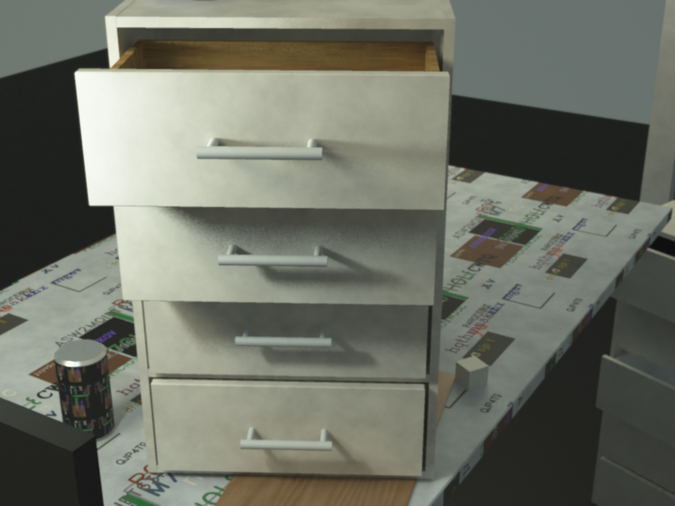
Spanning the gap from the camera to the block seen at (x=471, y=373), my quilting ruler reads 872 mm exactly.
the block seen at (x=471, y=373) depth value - 872 mm
